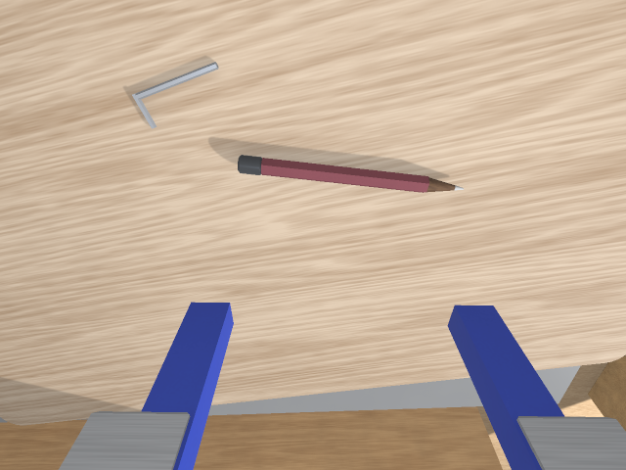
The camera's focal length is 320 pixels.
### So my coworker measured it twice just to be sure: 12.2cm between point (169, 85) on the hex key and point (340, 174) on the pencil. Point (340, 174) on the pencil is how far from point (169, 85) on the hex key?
12.2cm.

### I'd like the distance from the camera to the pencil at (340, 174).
22.2cm.

